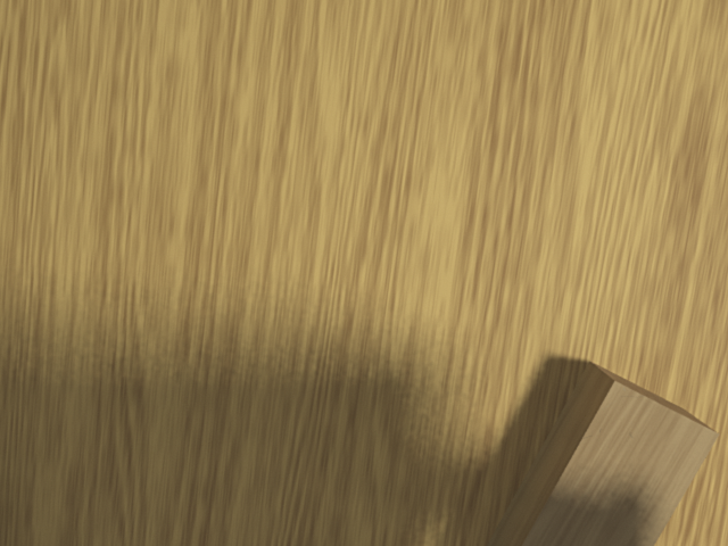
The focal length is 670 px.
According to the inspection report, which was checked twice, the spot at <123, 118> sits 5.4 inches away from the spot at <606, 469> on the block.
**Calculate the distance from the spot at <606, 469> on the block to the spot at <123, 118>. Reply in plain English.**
I get 5.4 inches.

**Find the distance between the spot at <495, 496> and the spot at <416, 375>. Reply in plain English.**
Straight line: 1.5 inches.

